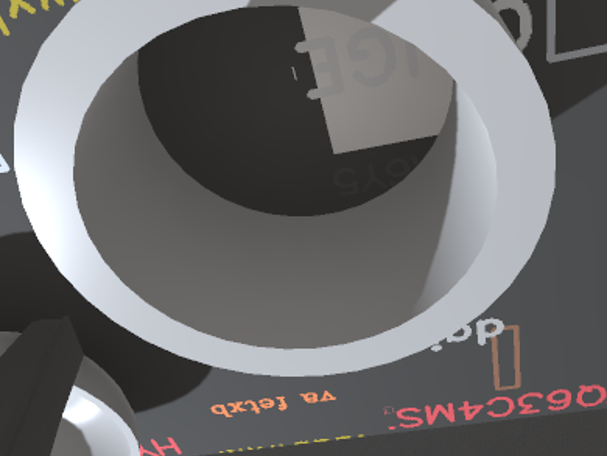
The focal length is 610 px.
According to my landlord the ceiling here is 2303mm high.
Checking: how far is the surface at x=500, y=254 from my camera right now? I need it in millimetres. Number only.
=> 117
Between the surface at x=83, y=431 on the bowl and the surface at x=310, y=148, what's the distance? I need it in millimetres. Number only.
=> 148
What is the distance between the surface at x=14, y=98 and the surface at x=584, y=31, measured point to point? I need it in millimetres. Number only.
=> 136
